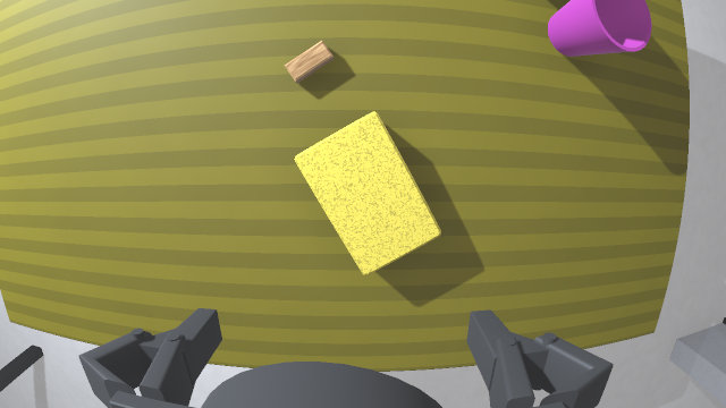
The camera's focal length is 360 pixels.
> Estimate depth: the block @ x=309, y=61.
Its depth is about 0.28 meters.
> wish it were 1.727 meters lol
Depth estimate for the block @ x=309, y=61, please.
Estimated at 0.28 meters.
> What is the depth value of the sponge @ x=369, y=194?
About 0.28 meters.
